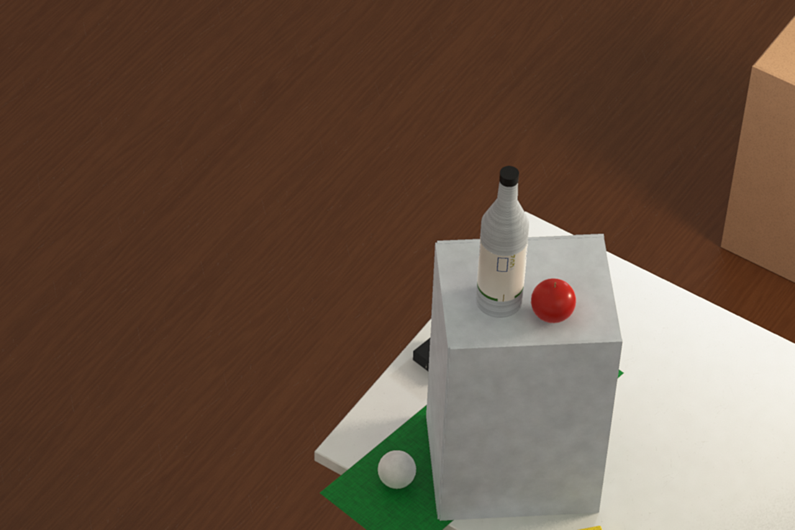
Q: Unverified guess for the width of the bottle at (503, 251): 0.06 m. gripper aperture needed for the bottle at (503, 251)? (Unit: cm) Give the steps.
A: Distance from the camera ≈ 411.0 cm
Endpoints: (480, 240), (527, 243)
Size in the image = √((527 - 480)² + (243 - 240)²) = 47 px
Focal length ≈ 2600 px
Physical size = distance from the camera × size in the image / focal length = 411.0 × 47 / 2600 = 7.4 cm
